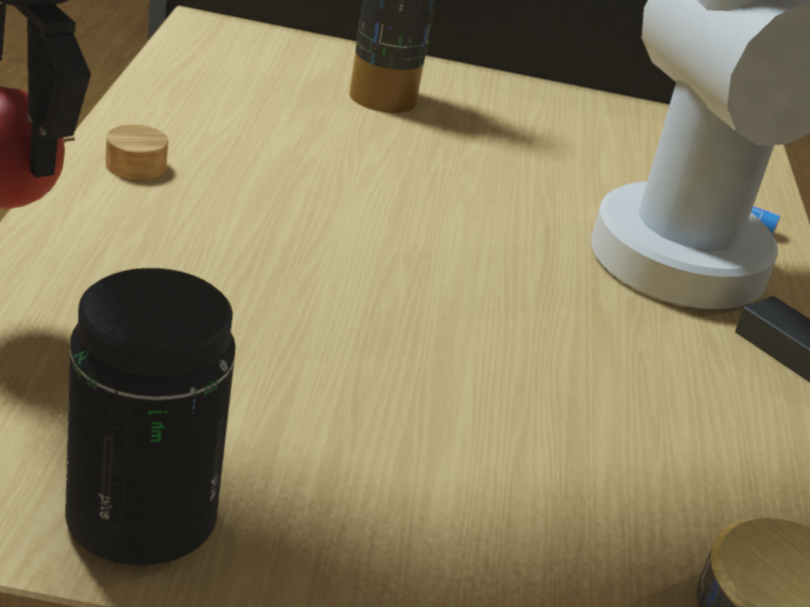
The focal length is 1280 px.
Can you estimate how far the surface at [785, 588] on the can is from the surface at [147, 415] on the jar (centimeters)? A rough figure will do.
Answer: about 31 cm
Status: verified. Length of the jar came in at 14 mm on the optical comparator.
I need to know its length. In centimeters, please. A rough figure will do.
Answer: 14 mm can't be right. It looks like about 14 cm.
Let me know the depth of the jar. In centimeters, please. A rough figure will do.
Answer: about 55 cm
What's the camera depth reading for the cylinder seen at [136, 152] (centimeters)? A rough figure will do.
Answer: about 90 cm
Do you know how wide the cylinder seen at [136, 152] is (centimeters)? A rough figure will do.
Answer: about 4 cm
